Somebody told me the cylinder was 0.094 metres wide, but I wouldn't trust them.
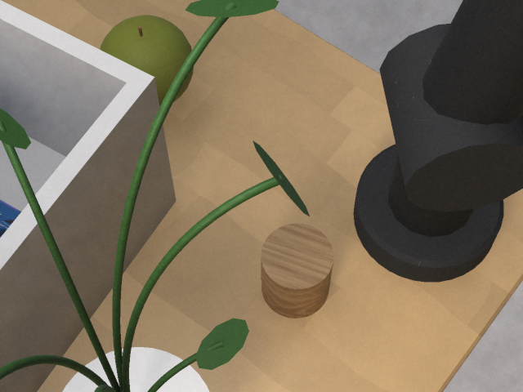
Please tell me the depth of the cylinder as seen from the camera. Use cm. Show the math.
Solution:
Real span ≈ 5.0 cm
Endpoints: (261, 271), (331, 271)
Span in pixels = 331 − 261 = 70 px
Focal length ≈ 940 px
Distance = focal length × real span ÷ span in pixels = 940 × 5.0 ÷ 70 = 67.1 cm
